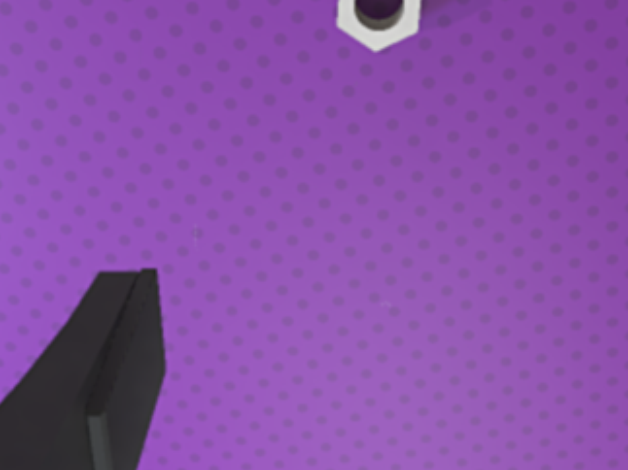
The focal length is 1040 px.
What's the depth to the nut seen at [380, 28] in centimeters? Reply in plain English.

33.7 cm or so.

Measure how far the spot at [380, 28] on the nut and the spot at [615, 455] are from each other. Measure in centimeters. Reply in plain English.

About 20.6 cm.

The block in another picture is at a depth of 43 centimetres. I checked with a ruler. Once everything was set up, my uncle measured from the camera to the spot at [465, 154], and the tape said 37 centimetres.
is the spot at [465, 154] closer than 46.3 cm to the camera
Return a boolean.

True

